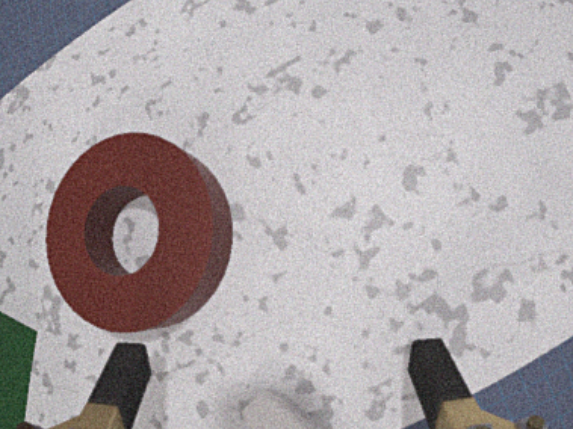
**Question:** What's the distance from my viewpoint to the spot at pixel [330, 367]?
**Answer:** approximately 14.6 cm

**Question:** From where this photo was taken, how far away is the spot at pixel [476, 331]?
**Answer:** approximately 13.7 cm

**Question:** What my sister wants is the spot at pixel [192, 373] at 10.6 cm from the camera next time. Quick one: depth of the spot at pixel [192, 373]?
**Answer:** approximately 15.6 cm

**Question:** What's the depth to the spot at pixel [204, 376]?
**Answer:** approximately 15.5 cm

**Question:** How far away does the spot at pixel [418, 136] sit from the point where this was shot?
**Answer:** approximately 15.1 cm

